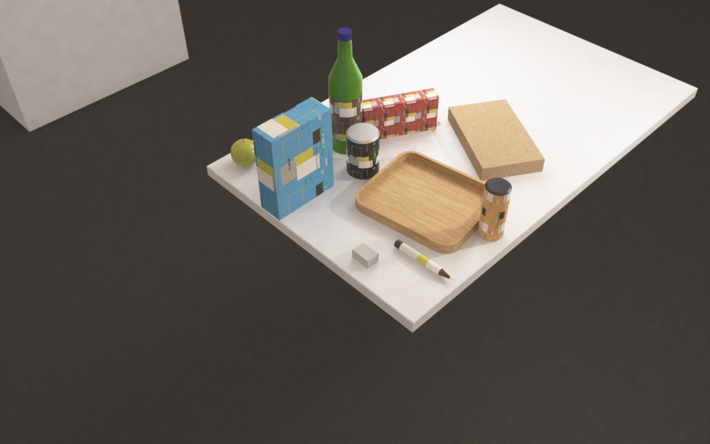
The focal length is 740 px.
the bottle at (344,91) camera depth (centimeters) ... 162
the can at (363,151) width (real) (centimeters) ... 7
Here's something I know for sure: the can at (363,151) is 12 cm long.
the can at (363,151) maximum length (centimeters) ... 12
